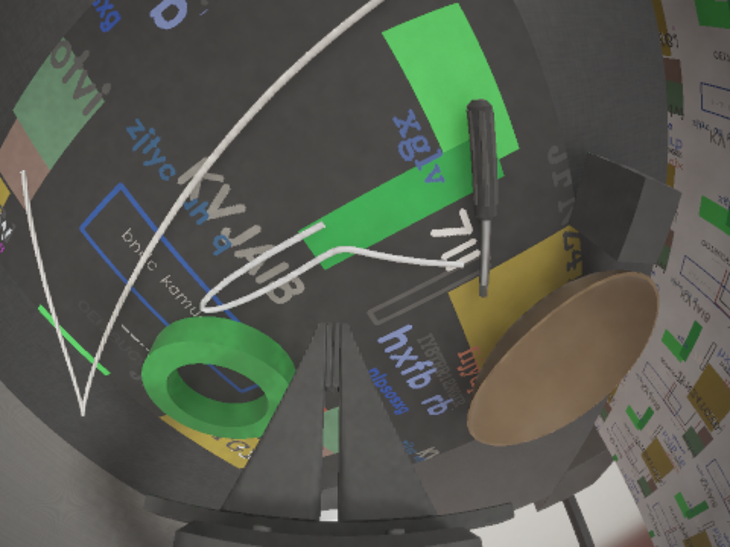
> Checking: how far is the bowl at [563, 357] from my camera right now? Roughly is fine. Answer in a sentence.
The distance between the lens and the bowl at [563, 357] is 26 cm.
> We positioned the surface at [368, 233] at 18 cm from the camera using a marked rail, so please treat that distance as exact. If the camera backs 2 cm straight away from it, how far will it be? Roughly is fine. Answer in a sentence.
That comes to 20 cm.
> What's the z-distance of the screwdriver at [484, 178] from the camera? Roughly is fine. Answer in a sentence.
Along the camera's viewing axis, the screwdriver at [484, 178] is 16 cm out.
